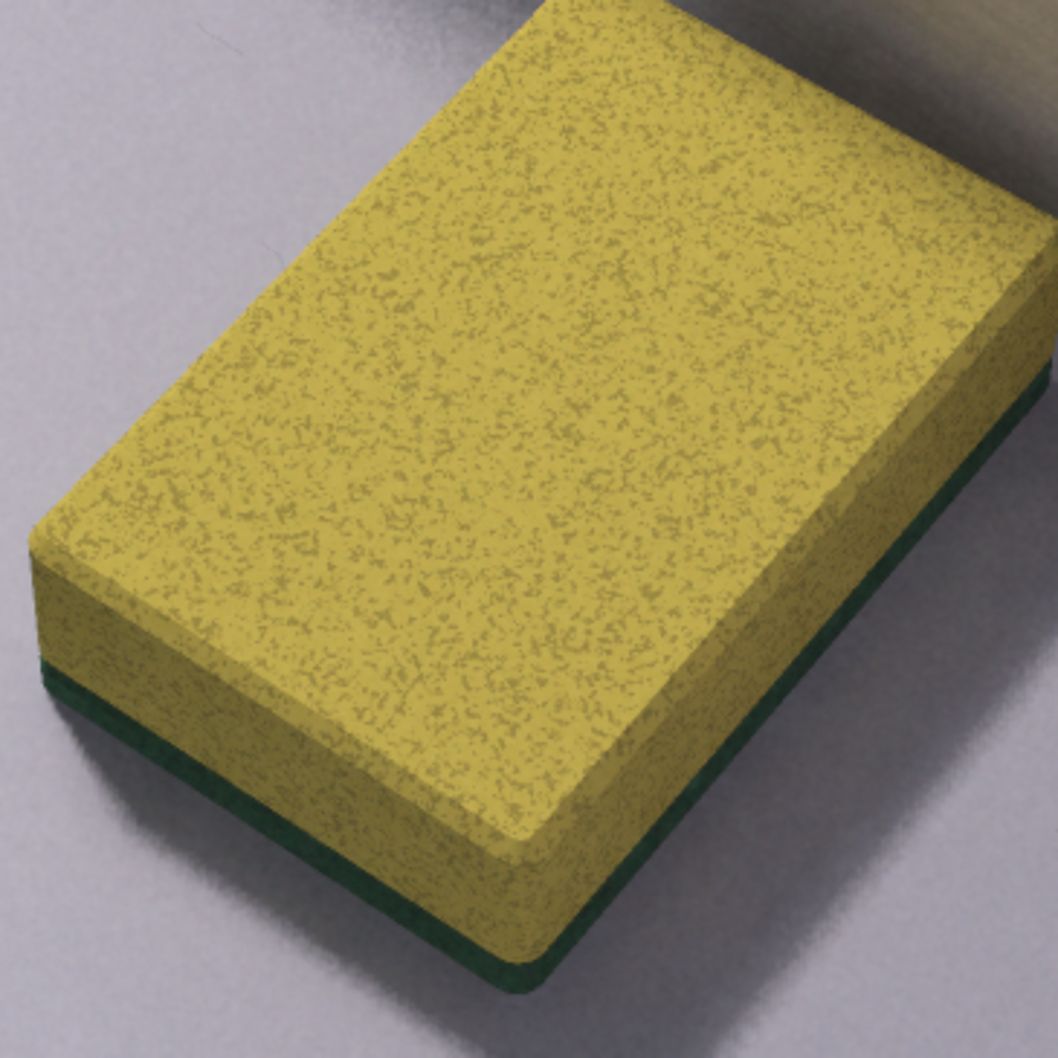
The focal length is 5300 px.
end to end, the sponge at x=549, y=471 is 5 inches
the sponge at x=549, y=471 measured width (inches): 3
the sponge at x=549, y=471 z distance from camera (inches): 27
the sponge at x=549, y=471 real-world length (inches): 5
